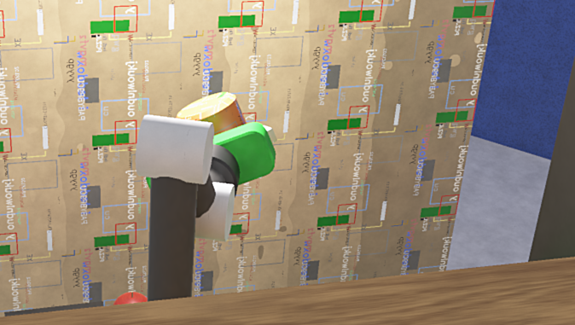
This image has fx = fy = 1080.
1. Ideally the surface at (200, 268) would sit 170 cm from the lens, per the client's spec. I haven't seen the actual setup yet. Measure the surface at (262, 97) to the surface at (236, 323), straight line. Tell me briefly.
They're about 114.4 cm apart.
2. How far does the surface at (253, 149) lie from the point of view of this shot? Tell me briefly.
Its depth is about 127.6 cm.
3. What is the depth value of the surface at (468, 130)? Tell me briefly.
That's 209 cm.
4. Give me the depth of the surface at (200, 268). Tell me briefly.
209 cm from the camera.
